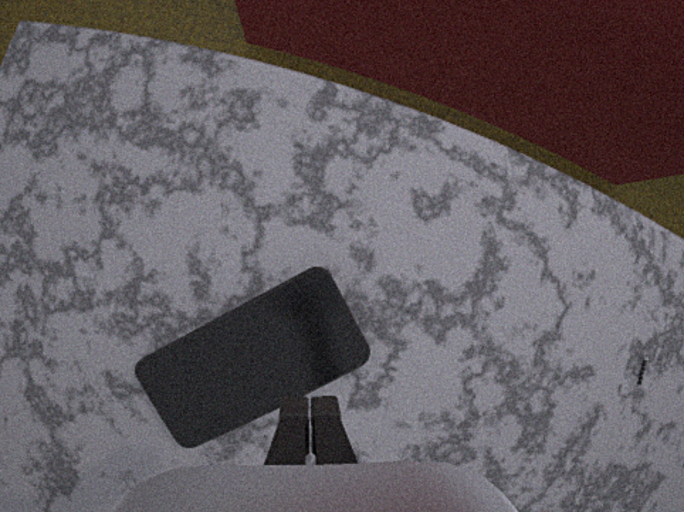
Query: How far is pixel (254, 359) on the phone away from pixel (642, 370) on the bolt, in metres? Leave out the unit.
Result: 0.302
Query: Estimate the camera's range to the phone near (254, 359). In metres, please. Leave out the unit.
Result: 0.261
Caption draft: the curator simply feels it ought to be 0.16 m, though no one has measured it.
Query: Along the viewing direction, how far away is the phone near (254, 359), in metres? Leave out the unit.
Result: 0.261
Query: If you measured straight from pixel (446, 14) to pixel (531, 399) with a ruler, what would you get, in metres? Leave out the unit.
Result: 0.607
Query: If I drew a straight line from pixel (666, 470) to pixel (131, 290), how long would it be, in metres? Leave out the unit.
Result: 0.485
